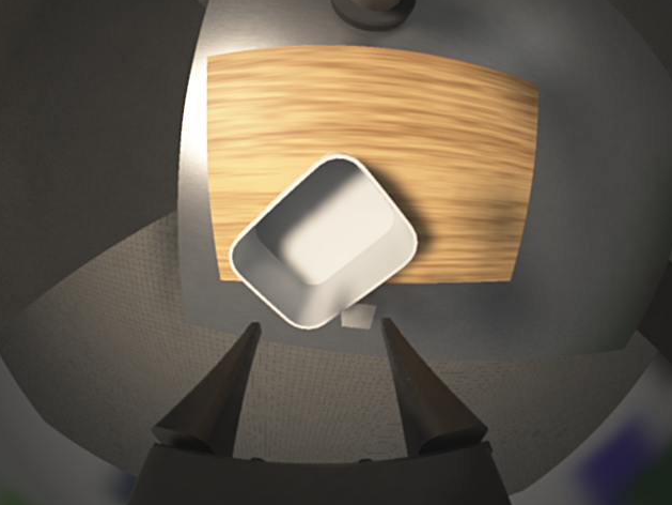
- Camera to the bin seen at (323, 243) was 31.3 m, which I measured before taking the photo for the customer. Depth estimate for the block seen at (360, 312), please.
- 31.3 centimeters
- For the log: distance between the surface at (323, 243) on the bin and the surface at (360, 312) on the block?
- 9.1 centimeters
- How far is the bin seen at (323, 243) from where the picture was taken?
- I think there's been a mix-up: it looks like 31.3 centimeters, not 31.3 m.
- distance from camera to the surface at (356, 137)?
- 27.1 centimeters
